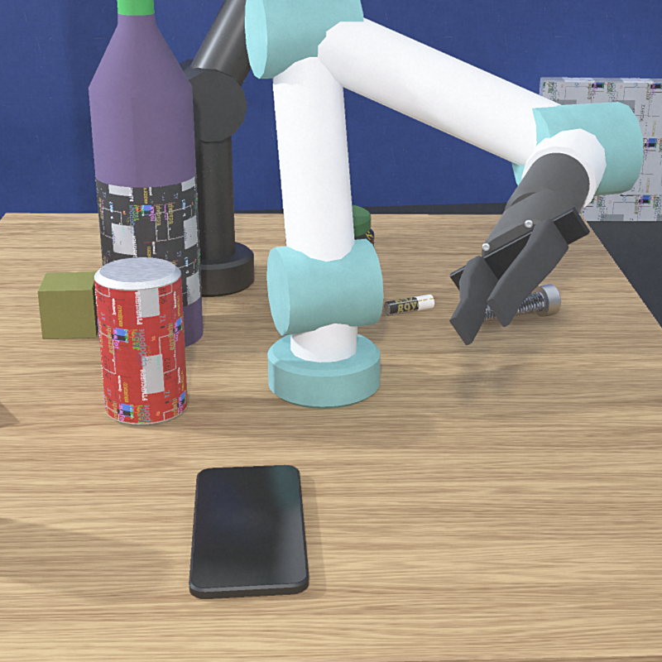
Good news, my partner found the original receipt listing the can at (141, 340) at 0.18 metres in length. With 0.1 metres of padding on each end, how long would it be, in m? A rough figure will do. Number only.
0.38
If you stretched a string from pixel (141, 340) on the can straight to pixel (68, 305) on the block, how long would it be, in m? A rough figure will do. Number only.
0.28
